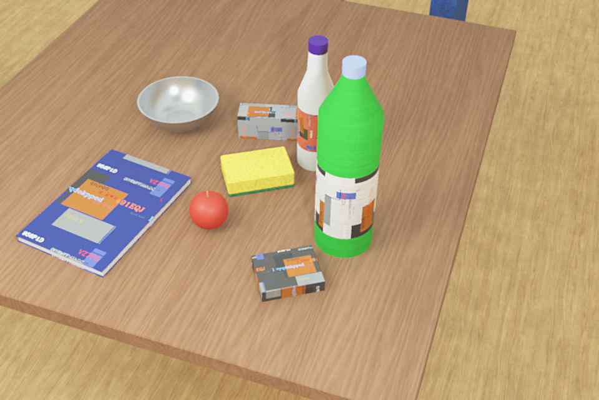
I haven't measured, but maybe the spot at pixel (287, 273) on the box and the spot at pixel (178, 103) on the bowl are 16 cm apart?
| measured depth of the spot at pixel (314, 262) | 112.8 cm |
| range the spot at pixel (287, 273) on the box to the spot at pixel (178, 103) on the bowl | 47.6 cm |
